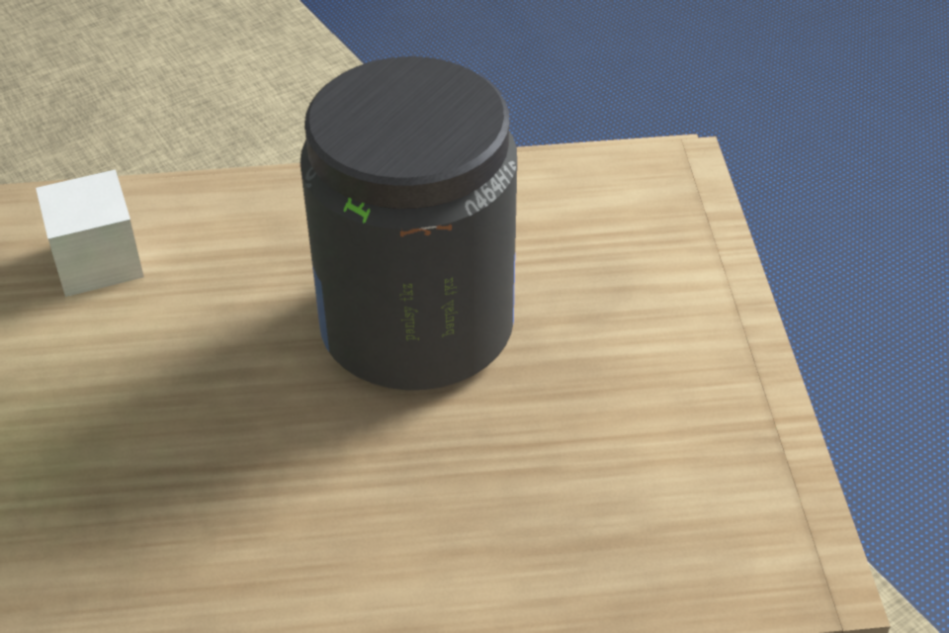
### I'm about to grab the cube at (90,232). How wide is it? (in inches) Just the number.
1.3

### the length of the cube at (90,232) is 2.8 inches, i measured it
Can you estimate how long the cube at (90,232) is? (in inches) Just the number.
2.8

